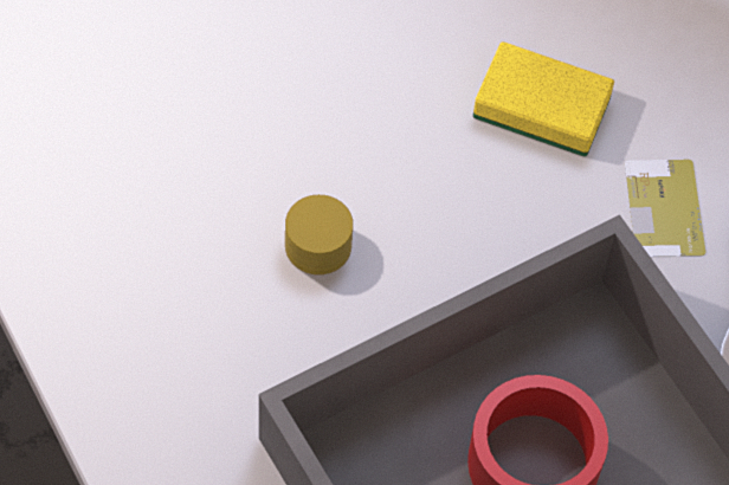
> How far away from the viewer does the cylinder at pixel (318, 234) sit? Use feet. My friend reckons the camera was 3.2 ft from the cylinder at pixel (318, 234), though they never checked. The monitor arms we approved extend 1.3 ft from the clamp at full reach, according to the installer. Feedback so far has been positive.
5.3
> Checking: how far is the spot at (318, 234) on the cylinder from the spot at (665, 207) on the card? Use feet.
0.9
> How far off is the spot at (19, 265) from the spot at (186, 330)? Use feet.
0.5
